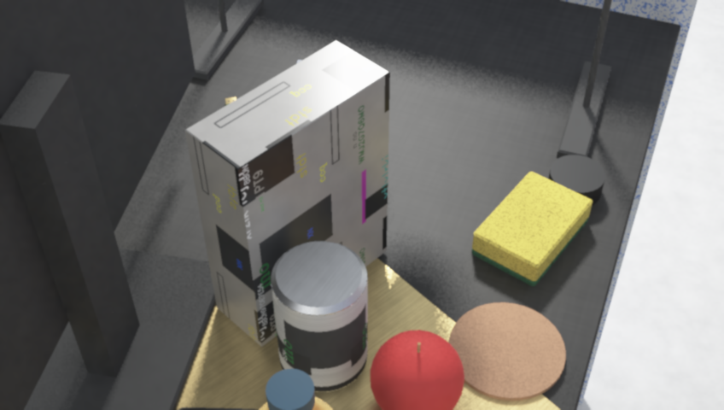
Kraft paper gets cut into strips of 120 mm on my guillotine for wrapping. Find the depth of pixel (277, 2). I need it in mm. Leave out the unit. 1189
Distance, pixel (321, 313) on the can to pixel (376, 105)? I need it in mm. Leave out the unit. 170
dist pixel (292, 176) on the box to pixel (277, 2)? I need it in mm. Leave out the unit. 521
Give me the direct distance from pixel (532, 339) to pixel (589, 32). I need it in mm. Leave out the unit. 472
